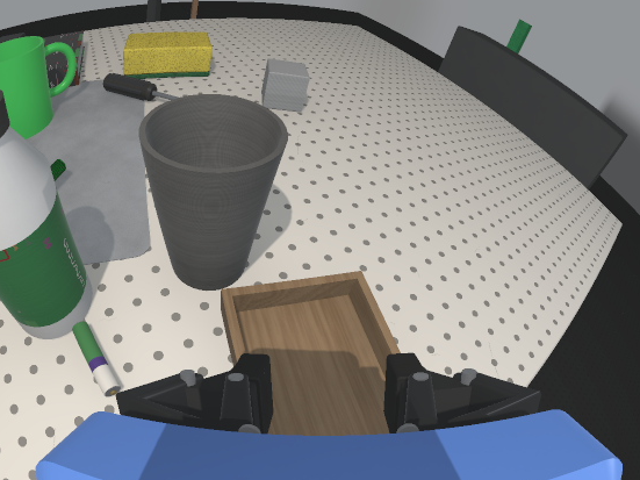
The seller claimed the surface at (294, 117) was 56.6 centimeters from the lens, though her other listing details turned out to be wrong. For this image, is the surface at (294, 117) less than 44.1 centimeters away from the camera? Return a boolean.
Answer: true
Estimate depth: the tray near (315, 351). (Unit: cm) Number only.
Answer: 19.9
